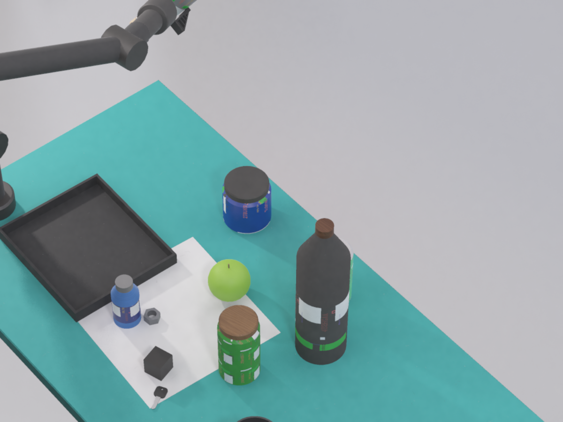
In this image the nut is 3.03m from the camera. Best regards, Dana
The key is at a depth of 2.92m.
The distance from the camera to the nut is 3.03m.
